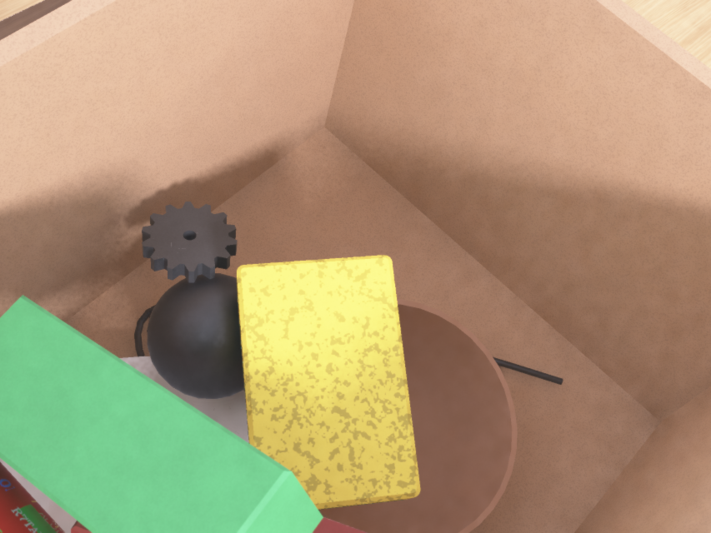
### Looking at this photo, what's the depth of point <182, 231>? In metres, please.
0.465 m.

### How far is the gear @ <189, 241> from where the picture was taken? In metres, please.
0.462 m.

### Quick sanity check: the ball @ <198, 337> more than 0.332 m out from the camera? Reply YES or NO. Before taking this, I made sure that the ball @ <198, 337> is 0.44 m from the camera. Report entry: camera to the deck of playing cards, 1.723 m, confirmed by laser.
YES.

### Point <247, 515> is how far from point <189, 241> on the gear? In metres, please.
0.221 m.

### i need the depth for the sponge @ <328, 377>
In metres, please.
0.418 m.

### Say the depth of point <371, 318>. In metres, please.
0.428 m.

